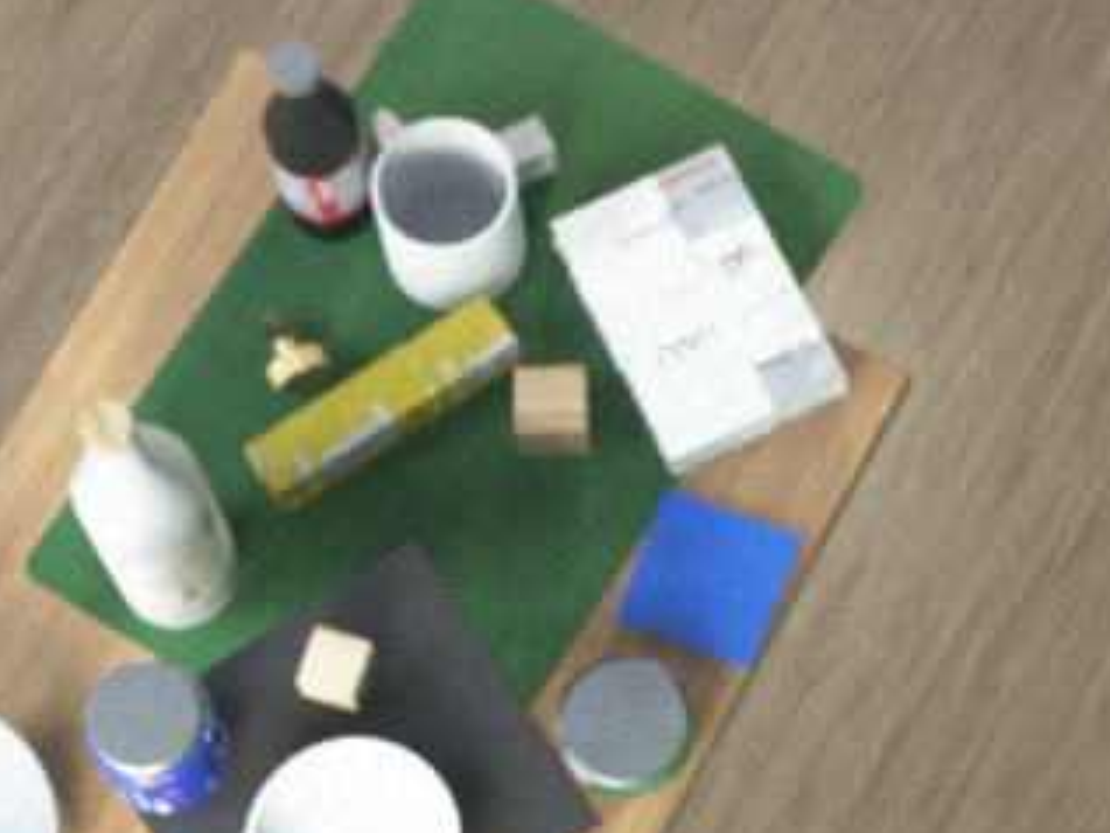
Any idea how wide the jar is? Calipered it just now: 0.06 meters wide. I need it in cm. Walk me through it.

True span ≈ 6.0 cm (your figure)
So the width is 6.0 cm.
